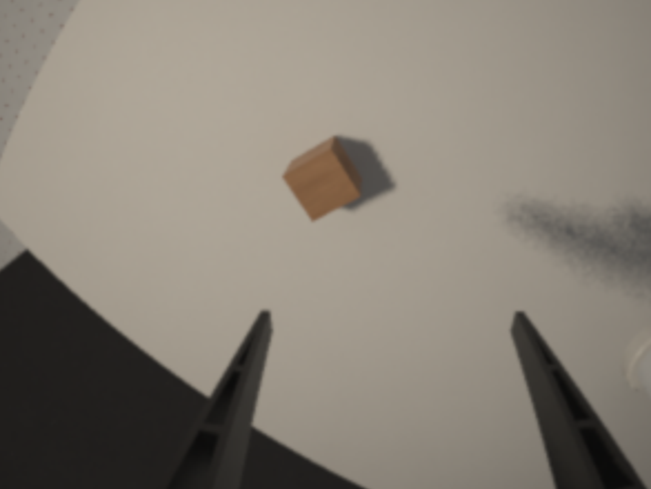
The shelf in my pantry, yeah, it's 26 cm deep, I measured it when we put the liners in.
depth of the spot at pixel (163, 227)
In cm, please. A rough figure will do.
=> 36 cm
